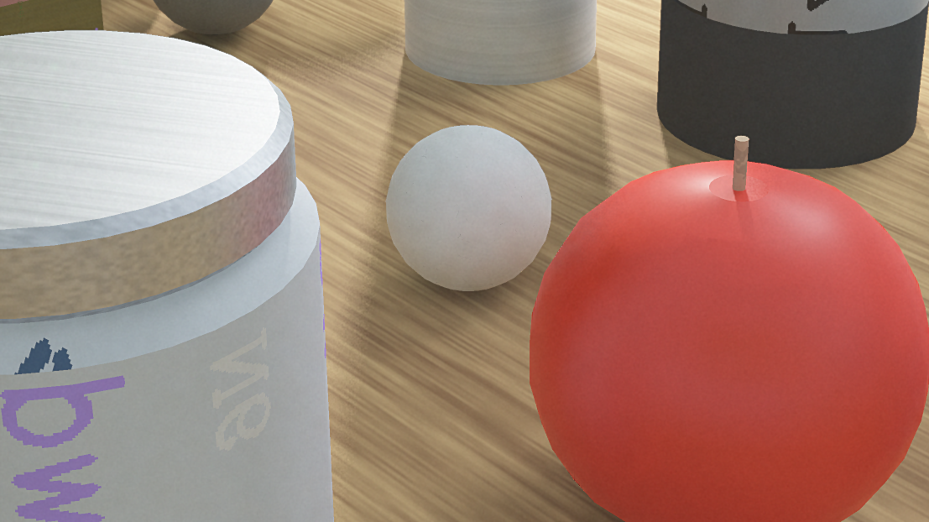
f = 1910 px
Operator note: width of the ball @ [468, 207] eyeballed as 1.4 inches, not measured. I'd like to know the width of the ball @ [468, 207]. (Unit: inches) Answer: About 1.5 inches
